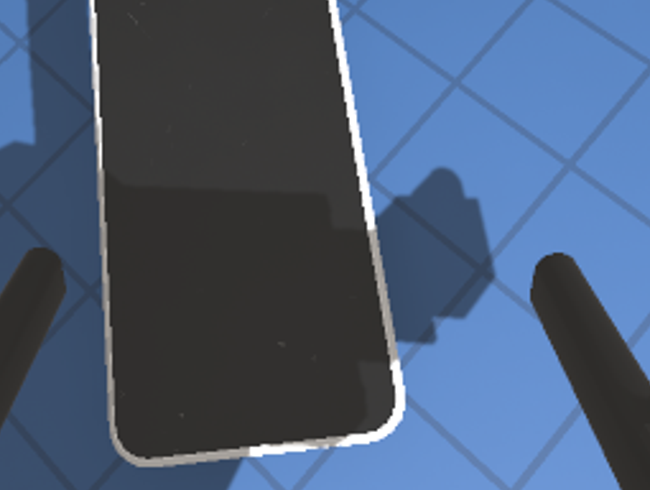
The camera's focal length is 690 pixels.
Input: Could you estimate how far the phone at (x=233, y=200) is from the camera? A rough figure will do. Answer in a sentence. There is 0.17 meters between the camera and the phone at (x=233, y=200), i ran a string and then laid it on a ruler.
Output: I'll go with the given 0.17 meters.
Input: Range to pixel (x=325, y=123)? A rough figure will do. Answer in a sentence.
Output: The depth is 0.17 meters.
